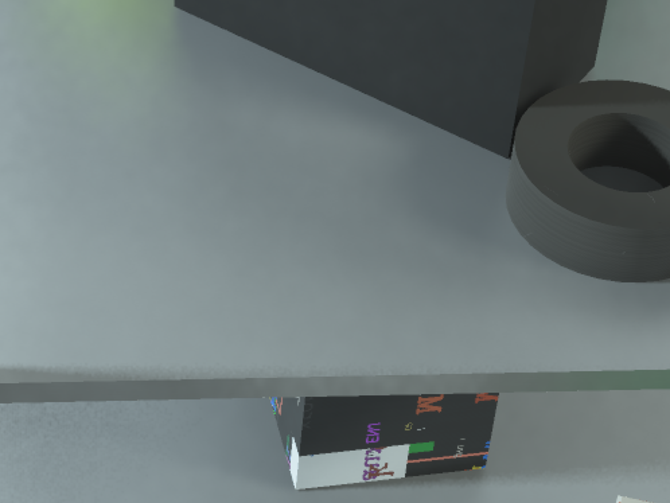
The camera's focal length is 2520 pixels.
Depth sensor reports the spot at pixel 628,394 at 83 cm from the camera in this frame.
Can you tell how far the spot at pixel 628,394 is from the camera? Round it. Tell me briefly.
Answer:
Depth: 83 cm.
